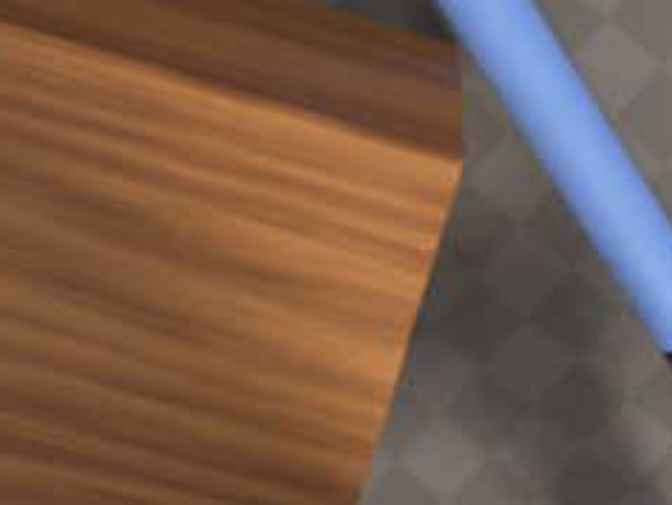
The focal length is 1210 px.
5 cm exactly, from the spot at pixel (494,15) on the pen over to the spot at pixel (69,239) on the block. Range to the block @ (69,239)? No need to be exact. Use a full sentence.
The distance from the camera to the block @ (69,239) is 8 cm.
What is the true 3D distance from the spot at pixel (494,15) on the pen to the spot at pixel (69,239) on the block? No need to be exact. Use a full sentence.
The straight-line distance between the spot at pixel (494,15) on the pen and the spot at pixel (69,239) on the block is 5 cm.
